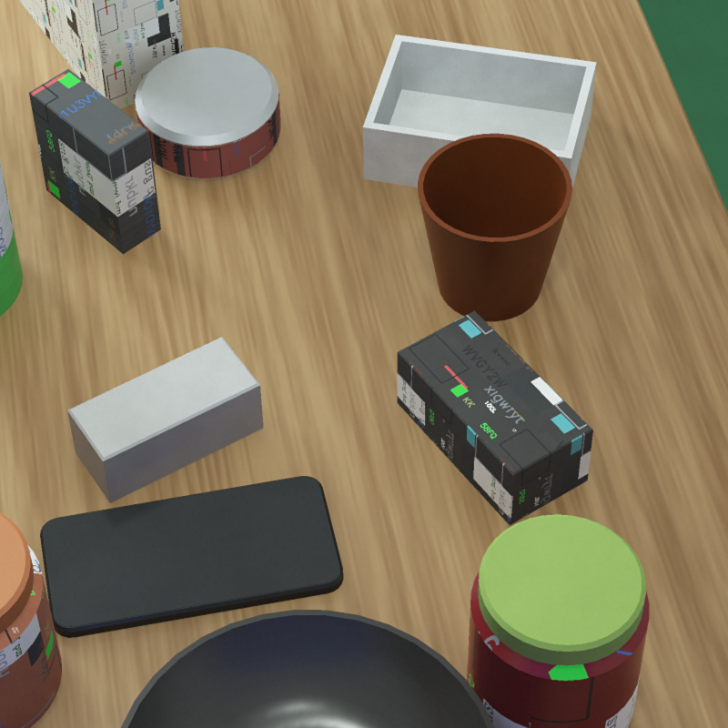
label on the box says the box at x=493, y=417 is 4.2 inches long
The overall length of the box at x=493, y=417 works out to 4.2 inches.
